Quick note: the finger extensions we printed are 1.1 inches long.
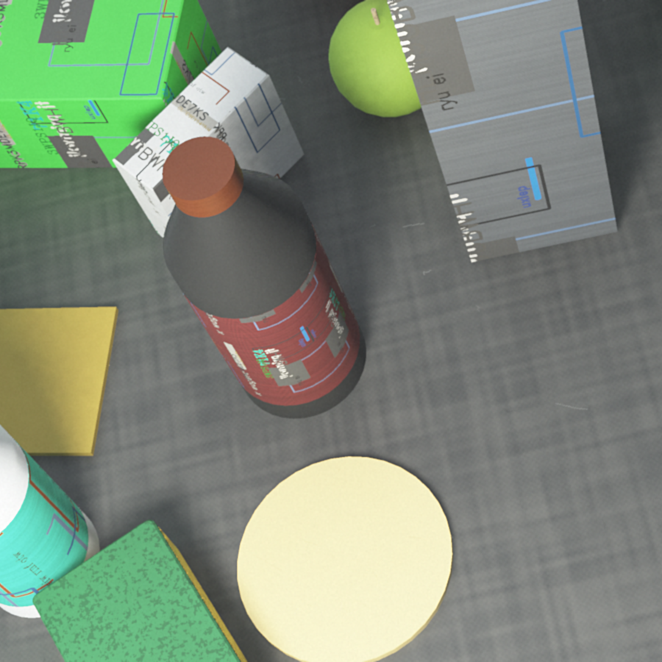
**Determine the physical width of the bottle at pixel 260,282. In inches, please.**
2.4

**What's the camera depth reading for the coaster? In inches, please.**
31.3

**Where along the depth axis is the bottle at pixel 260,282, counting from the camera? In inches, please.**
28.8

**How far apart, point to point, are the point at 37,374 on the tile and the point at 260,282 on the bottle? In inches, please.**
7.5

